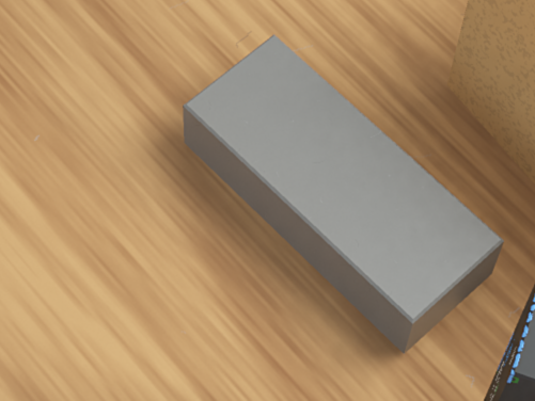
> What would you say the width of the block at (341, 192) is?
Roughly 0.065 metres
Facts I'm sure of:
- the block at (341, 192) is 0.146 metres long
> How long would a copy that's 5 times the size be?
0.73 metres
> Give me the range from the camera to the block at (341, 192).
Roughly 0.675 metres
